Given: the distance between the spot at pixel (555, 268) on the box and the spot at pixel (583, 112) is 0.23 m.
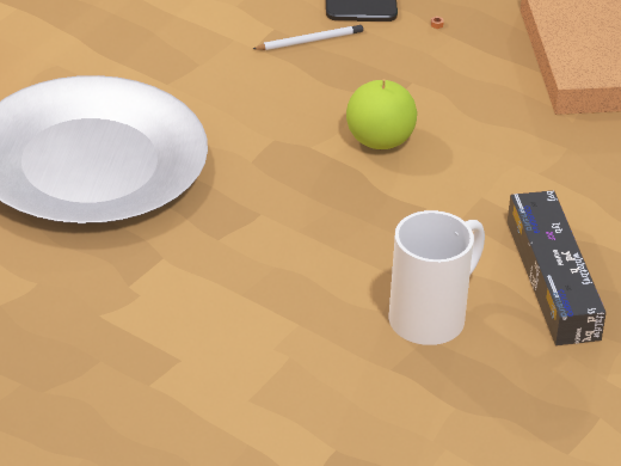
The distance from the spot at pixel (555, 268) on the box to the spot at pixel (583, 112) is 0.23 m.
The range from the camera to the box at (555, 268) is 1.62 m.
